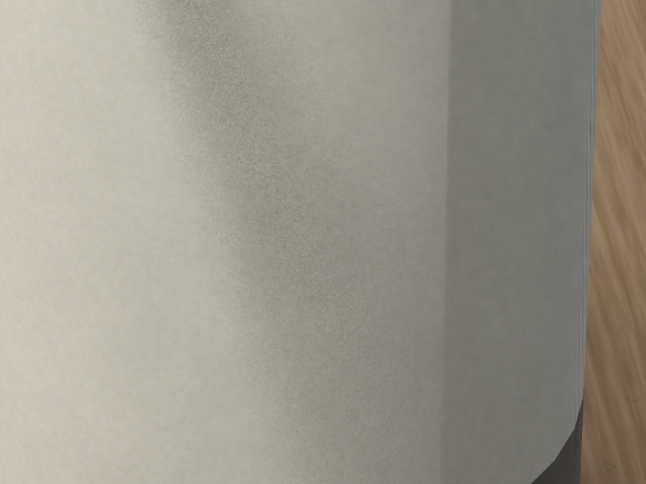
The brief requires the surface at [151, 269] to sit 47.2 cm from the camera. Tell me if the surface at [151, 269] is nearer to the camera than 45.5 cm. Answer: yes
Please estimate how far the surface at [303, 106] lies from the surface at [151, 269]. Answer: 2.8 cm
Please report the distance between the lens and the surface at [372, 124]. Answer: 38.2 cm
